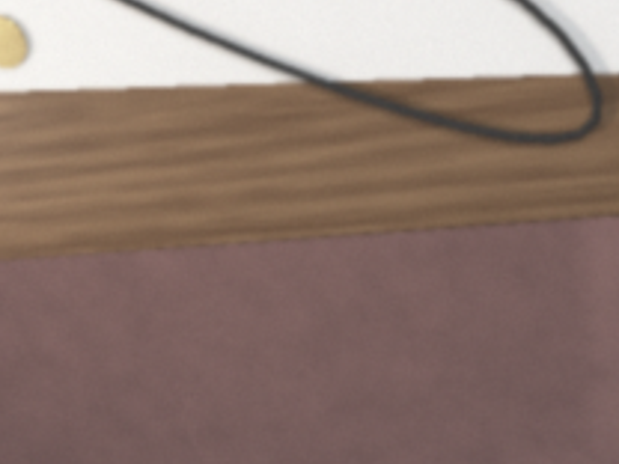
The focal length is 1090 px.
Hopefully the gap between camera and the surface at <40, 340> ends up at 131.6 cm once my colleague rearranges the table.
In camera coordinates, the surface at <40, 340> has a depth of 167.9 cm.
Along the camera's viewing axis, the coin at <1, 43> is 40.9 cm out.
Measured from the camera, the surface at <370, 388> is 153.5 cm away.
